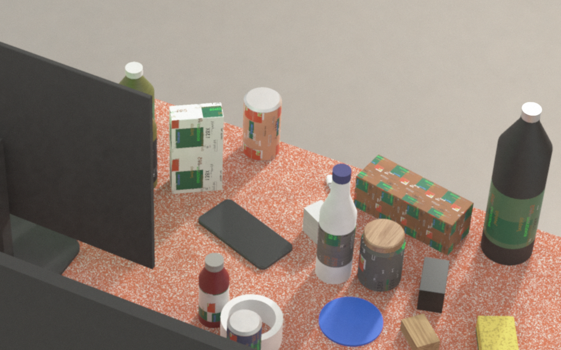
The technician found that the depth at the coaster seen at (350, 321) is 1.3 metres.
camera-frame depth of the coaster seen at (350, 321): 1.3 metres.
